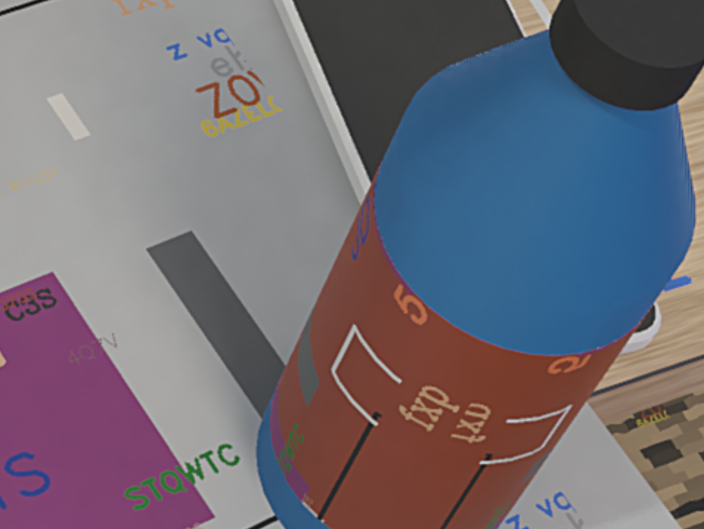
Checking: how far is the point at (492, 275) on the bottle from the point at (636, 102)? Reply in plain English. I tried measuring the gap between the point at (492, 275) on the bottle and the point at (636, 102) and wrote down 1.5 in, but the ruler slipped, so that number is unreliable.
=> The Euclidean distance from the point at (492, 275) on the bottle to the point at (636, 102) measures 1.9 in.
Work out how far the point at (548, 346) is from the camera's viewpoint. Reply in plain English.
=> The z-distance from the camera to the point at (548, 346) is 17.7 in.
